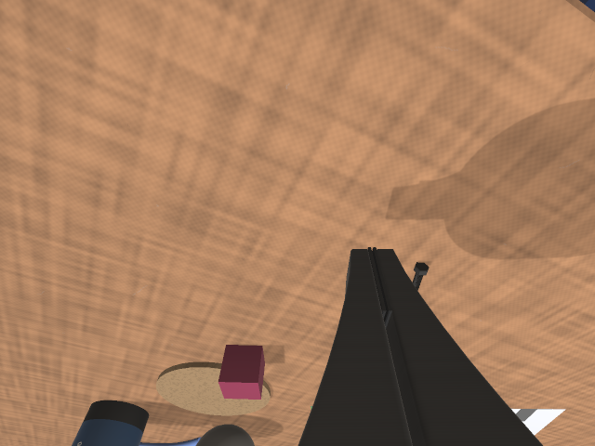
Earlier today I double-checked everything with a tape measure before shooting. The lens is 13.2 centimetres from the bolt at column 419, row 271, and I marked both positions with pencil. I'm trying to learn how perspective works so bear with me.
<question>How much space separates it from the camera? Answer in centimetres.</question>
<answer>13.2 cm</answer>
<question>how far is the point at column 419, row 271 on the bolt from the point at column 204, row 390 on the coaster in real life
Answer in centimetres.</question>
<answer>16.6 cm</answer>
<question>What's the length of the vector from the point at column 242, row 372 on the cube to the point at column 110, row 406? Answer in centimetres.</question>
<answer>13.5 cm</answer>
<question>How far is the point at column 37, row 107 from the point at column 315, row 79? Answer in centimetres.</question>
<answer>8.3 cm</answer>
